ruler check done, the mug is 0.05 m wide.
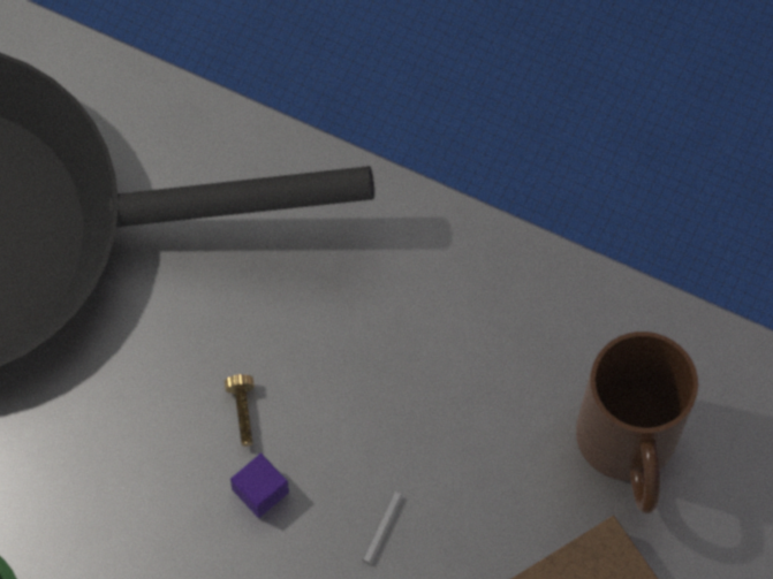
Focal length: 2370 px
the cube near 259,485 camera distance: 1.18 m
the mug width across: 0.05 m
